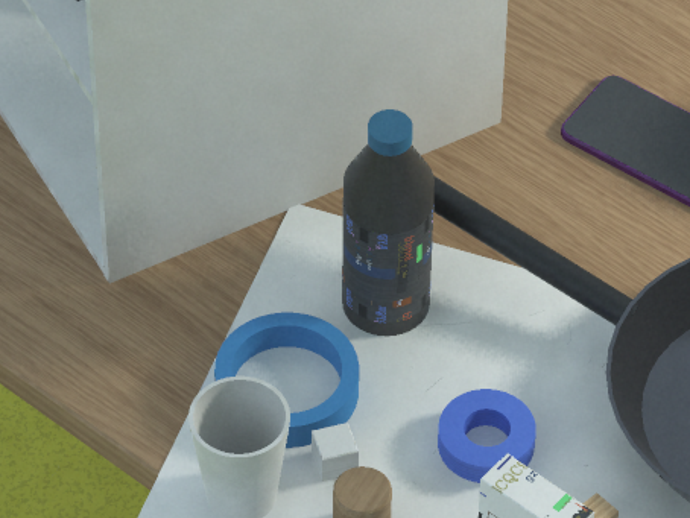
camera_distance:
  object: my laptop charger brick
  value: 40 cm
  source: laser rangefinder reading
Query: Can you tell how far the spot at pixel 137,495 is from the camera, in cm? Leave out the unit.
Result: 357
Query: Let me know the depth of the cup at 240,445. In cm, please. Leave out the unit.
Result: 259
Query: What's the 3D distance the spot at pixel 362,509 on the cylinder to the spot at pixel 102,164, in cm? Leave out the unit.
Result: 30
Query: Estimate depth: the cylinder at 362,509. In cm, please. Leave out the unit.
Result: 253
